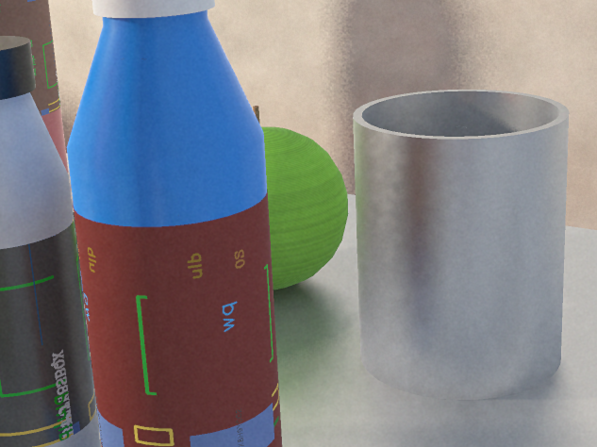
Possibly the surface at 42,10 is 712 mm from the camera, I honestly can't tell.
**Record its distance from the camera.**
611 mm

